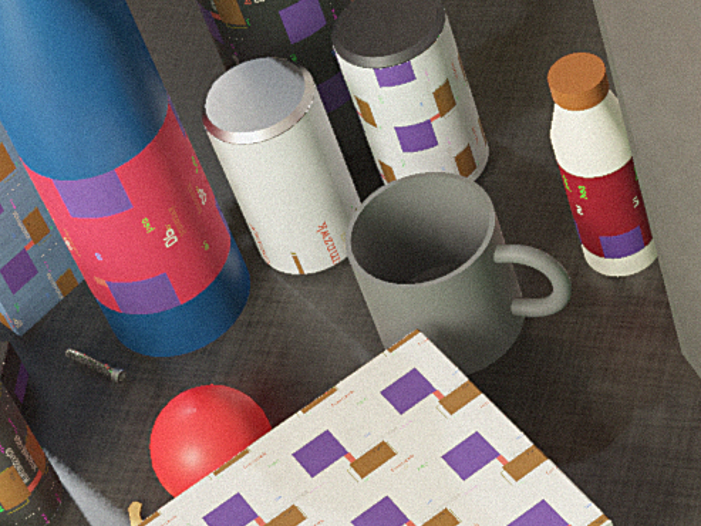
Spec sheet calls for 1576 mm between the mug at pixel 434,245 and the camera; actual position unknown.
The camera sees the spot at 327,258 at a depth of 1311 mm.
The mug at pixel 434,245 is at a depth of 1283 mm.
